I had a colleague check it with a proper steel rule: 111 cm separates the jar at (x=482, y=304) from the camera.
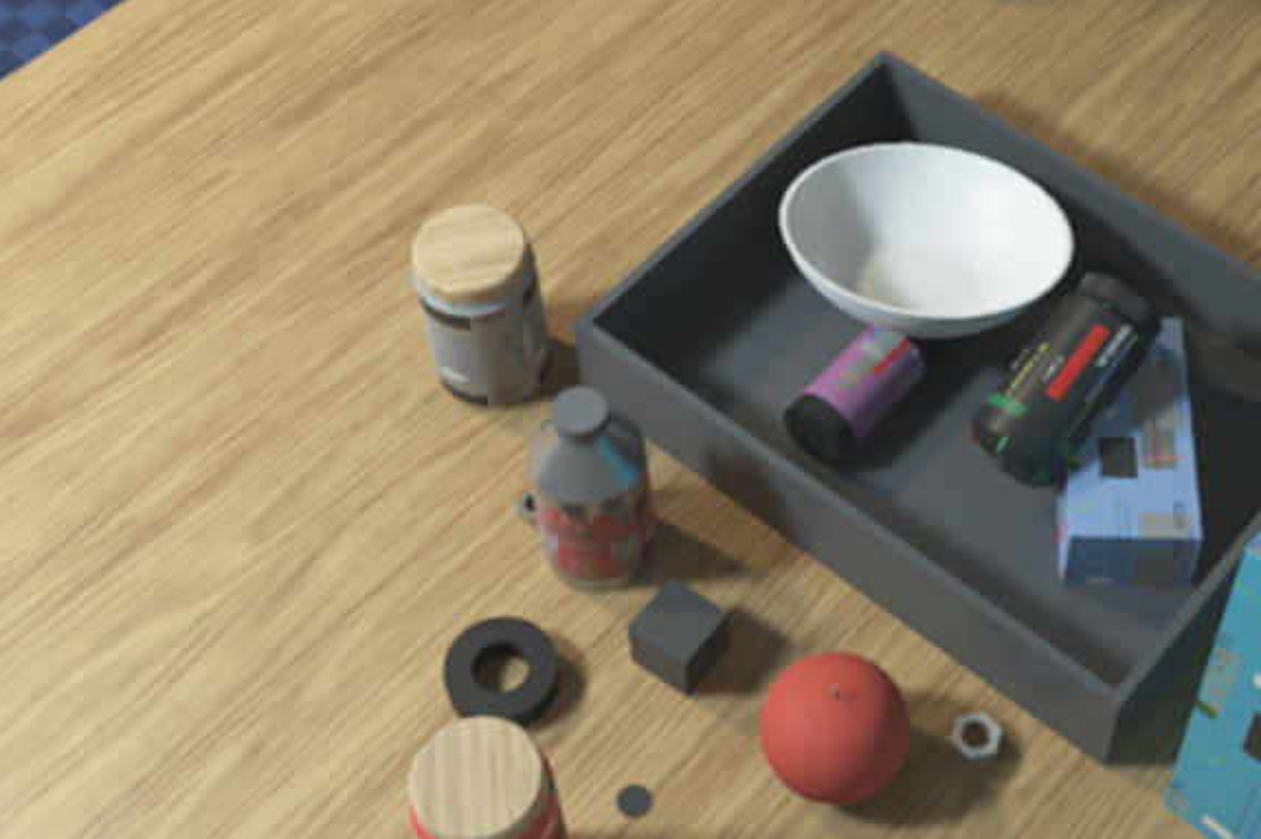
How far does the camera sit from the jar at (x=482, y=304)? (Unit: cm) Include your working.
Distance = 111.0 cm, as given
So the depth is 111.0 cm.
